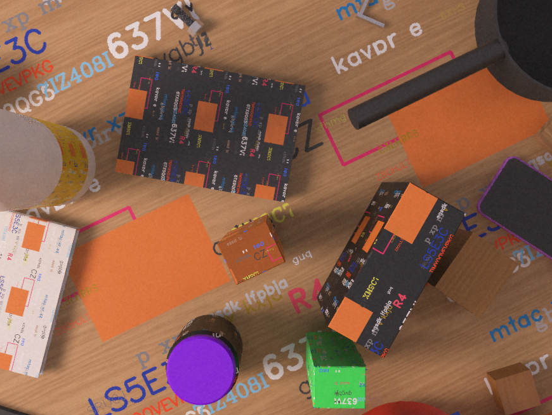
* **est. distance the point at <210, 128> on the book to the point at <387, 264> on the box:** 0.28 m
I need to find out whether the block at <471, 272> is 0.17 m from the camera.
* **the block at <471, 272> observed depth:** 0.89 m
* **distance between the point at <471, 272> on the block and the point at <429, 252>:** 0.13 m
